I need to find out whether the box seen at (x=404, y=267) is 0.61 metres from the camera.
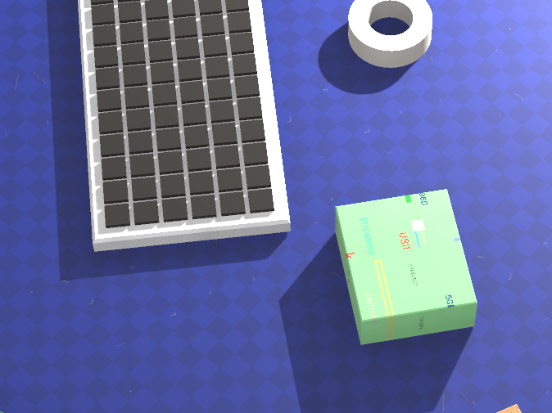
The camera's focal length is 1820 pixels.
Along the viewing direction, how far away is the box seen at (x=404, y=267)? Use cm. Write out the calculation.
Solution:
Physical size ≈ 7.7 cm
Edges: (346, 279), (463, 253)
Size in the image = √((463 - 346)² + (279 - 253)²) = 120 px
Distance = focal length · physical size / size in the image = 1820 · 7.7 / 120 = 116.8 cm
